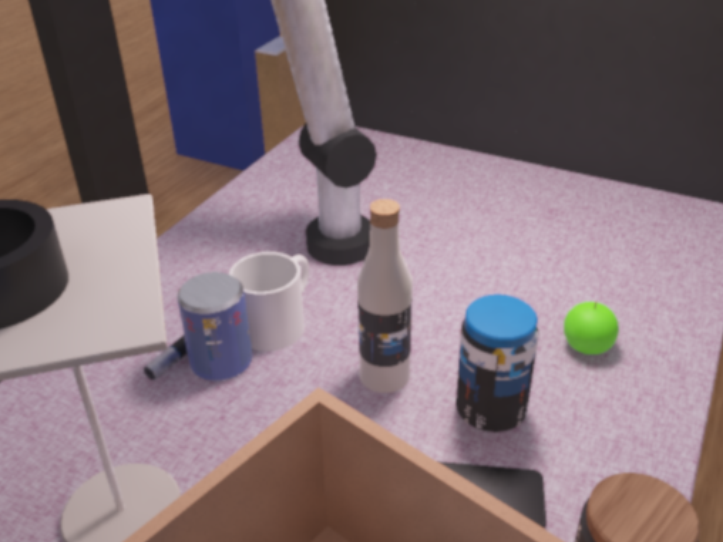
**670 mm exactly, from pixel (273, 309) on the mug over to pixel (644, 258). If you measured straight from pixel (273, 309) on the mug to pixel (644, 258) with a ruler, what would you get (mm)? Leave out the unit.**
670

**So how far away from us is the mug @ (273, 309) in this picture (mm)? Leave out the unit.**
1139

